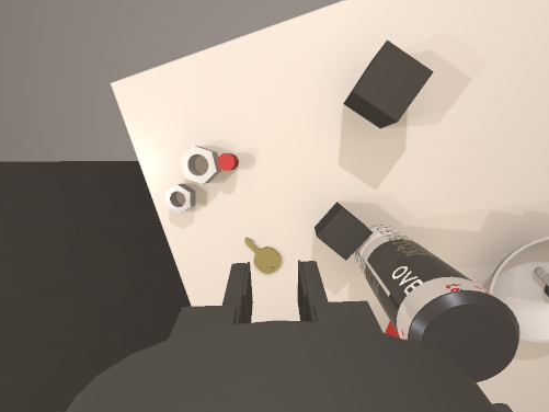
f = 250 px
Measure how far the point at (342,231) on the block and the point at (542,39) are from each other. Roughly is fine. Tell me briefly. Estimated: 23 cm.
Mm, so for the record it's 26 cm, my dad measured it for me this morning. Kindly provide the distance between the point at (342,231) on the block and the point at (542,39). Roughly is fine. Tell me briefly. That's given as 26 cm.
